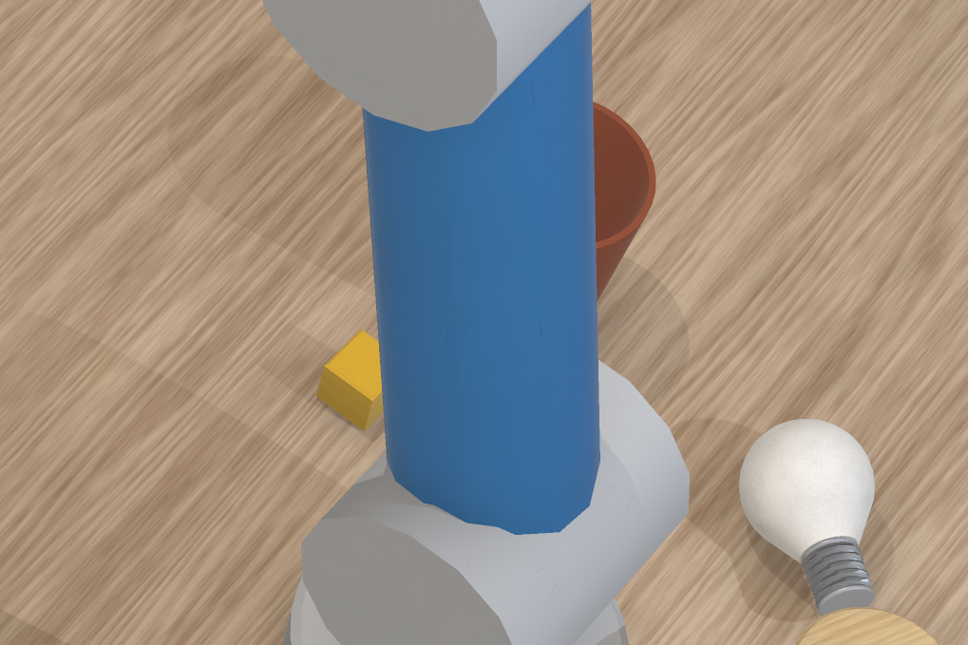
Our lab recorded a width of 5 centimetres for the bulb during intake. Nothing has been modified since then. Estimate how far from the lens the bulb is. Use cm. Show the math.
True size ~ 5.0 cm (your figure)
Endpoints: (747, 517), (867, 517)
Size in the image = 867 - 747 = 120 px
Focal length ~ 4720 px
Depth = focal length * true size / size in the image = 4720 * 5.0 / 120 = 196.7 cm
